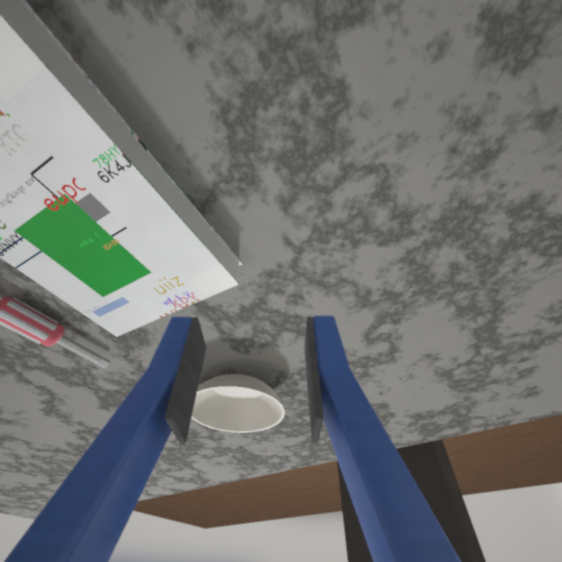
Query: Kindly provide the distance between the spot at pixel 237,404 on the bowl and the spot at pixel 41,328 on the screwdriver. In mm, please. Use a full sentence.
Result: A straight line from the spot at pixel 237,404 on the bowl to the spot at pixel 41,328 on the screwdriver would be 247 mm long.
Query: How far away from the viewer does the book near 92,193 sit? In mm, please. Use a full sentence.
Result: Relative to the camera, the book near 92,193 sits at a depth of 191 mm.
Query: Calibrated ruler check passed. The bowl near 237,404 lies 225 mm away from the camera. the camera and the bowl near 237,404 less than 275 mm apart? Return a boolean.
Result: True
